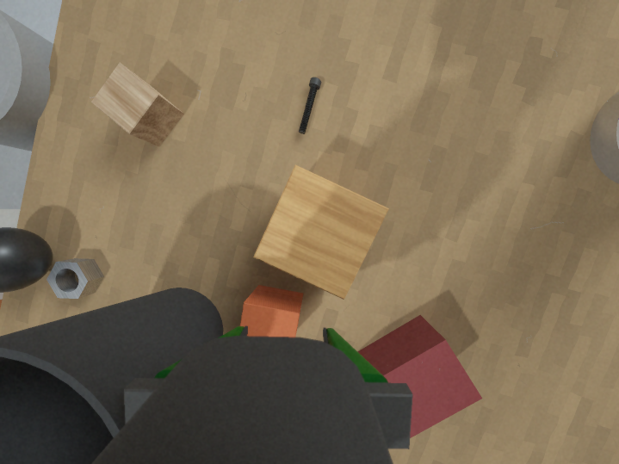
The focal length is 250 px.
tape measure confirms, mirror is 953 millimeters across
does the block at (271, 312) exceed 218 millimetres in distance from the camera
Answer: no
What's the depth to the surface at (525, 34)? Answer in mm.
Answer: 164 millimetres
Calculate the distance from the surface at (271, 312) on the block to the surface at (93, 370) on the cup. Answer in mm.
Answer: 80 millimetres
